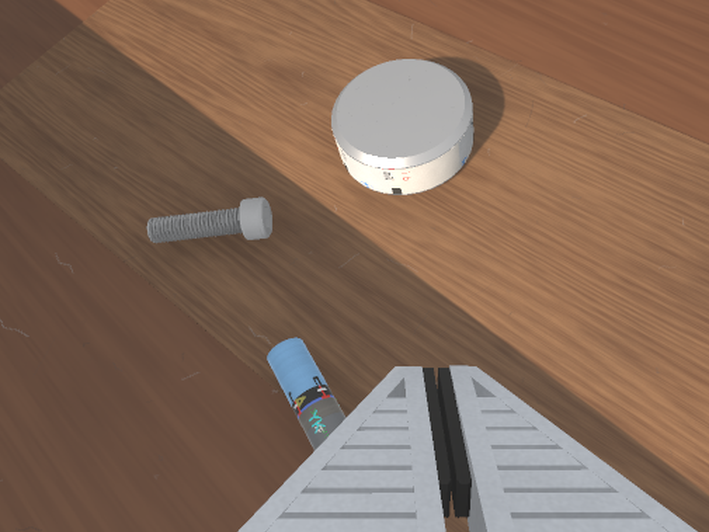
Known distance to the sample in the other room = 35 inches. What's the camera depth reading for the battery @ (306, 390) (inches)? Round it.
Approx. 13 inches.
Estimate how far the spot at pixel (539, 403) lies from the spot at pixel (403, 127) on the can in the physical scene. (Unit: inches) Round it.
Approx. 7 inches.
